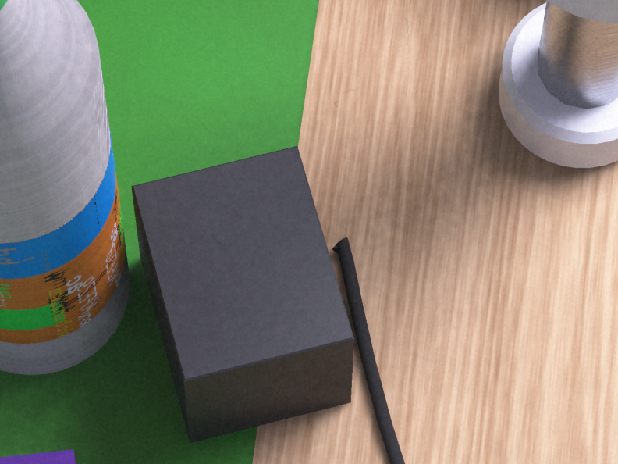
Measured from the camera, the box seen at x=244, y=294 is 1.28 metres away.
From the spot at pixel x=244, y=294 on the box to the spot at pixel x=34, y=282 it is 0.09 metres.
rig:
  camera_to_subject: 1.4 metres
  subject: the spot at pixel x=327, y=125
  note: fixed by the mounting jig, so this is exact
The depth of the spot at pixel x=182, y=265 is 1.28 metres.
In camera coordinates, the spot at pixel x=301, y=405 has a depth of 1.33 metres.
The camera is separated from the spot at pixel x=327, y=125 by 1.4 metres.
